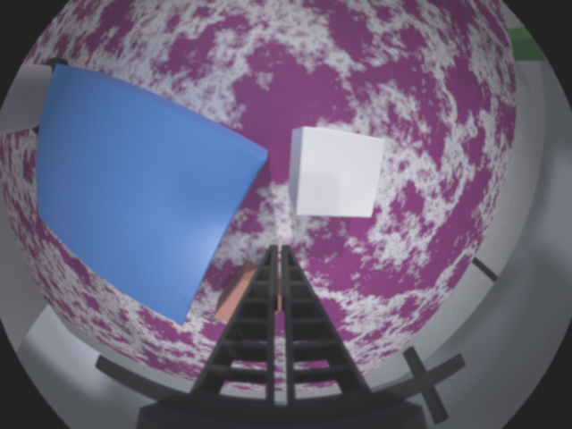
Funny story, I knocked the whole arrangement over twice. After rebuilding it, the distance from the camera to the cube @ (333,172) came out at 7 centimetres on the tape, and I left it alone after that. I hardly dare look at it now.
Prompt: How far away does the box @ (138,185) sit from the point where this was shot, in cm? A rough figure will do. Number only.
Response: 6

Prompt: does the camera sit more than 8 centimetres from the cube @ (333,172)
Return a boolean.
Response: false

